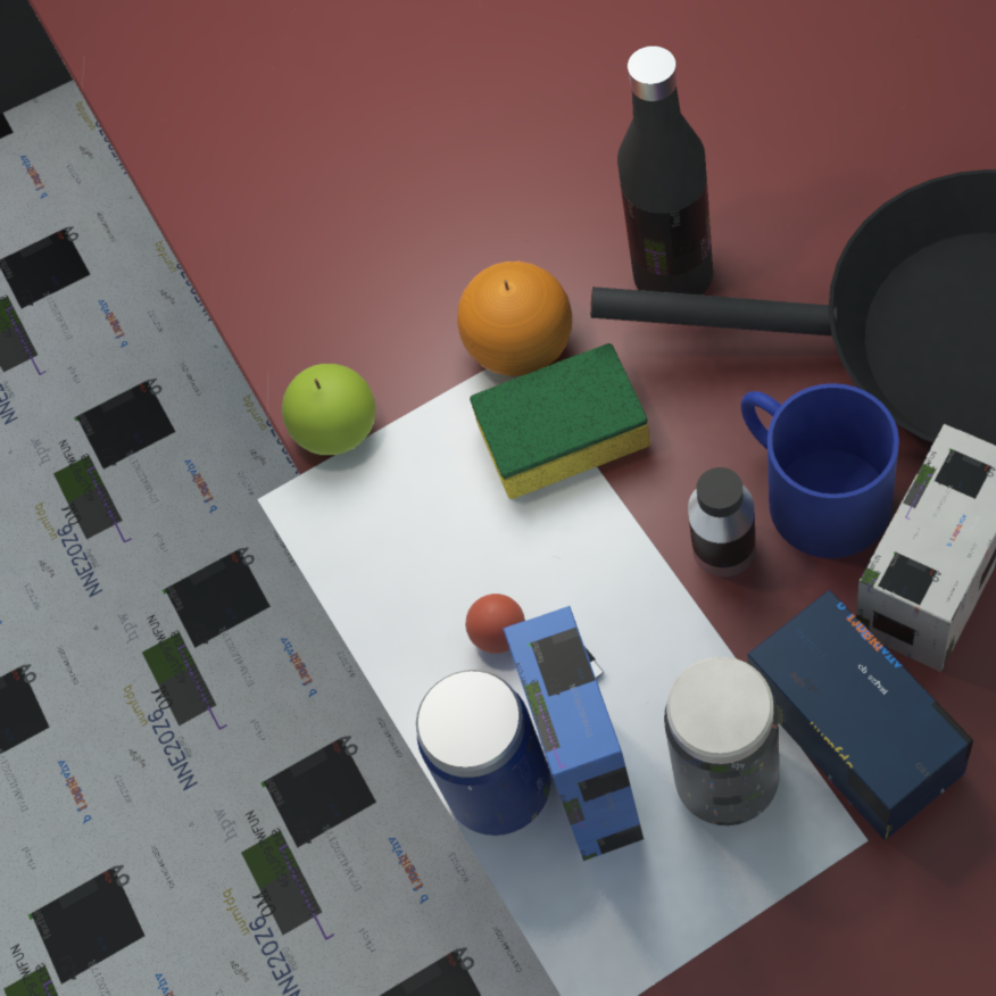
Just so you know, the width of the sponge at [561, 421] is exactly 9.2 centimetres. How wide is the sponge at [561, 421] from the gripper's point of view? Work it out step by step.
Actual size ≈ 9.2 cm (from the question)
There's nothing to calculate: the width is 9.2 cm.
